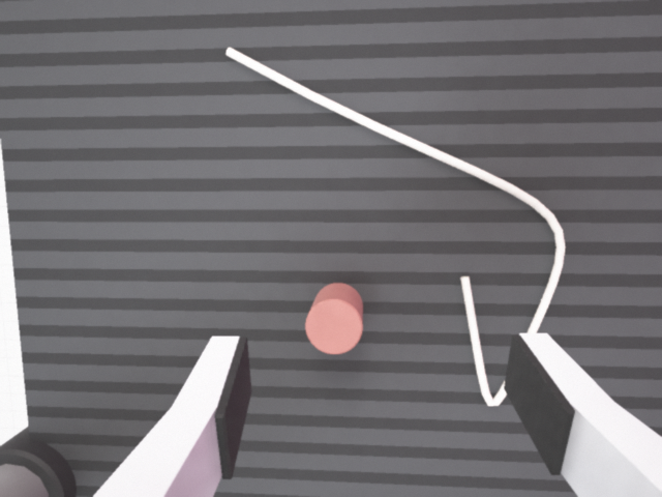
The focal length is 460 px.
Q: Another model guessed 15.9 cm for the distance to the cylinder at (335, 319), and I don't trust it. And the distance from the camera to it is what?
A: 32.6 cm
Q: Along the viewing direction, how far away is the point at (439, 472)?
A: 39.7 cm
